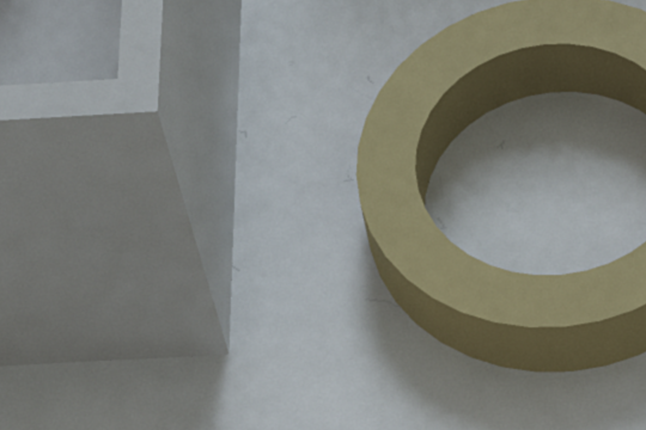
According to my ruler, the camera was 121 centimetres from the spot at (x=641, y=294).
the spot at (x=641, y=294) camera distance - 121 centimetres.
